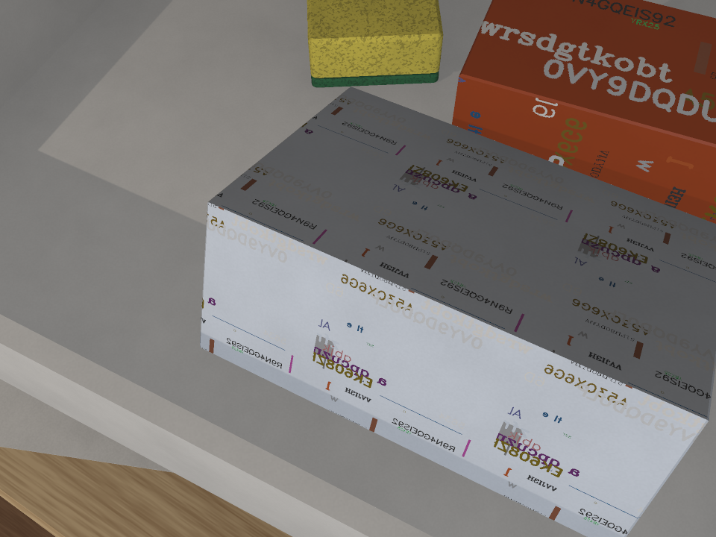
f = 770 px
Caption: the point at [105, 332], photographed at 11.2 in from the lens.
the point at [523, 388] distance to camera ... 7.7 in
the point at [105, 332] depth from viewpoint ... 11.2 in
